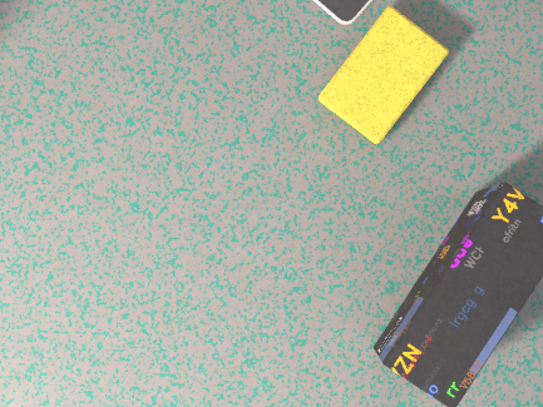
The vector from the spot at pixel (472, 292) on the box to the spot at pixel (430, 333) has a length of 4.2 centimeters.
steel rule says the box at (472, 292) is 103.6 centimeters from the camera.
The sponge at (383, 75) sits 120.4 centimeters from the camera.
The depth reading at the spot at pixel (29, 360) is 123.2 centimeters.
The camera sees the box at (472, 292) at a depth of 103.6 centimeters.
